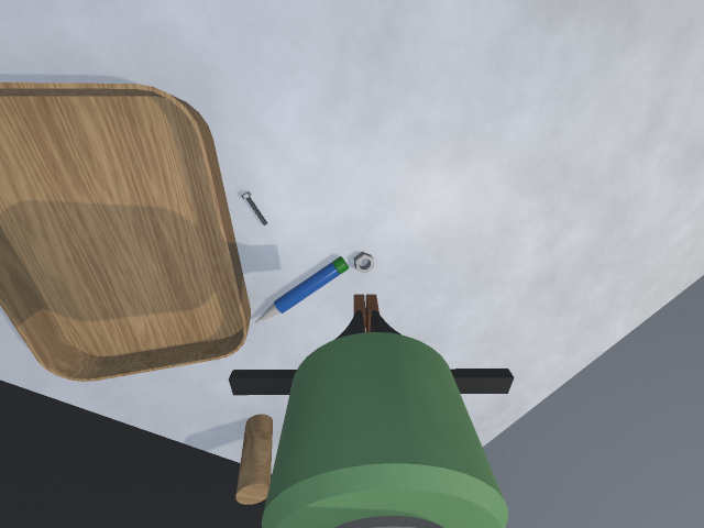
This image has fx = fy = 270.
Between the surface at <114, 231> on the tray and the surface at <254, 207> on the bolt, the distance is 9.6 centimetres.
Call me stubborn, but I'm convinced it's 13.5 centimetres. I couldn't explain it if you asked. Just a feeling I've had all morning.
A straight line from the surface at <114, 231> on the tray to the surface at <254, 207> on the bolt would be 9.6 centimetres long.
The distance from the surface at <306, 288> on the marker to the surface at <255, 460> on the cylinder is 16.9 centimetres.
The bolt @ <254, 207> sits 20.2 centimetres from the camera.
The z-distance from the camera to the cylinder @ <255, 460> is 24.8 centimetres.
